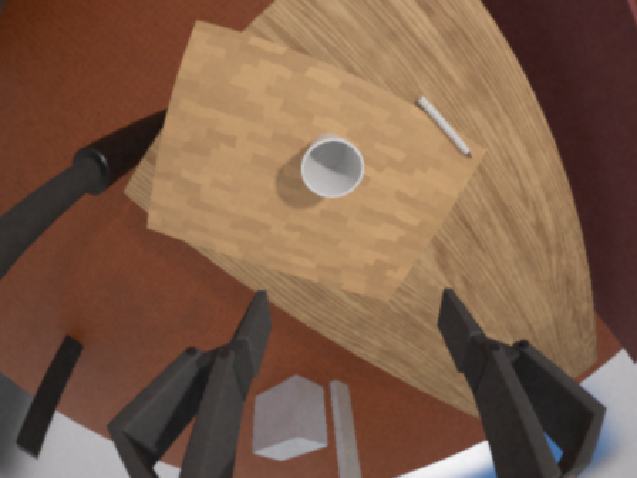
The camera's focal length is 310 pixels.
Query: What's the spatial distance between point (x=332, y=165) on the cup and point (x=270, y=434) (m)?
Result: approx. 1.742 metres
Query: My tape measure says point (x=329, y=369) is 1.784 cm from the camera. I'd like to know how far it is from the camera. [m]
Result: I think there's been a mix-up: it looks like 1.784 metres, not 1.784 cm.
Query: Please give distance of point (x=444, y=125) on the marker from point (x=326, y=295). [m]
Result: approx. 0.386 metres
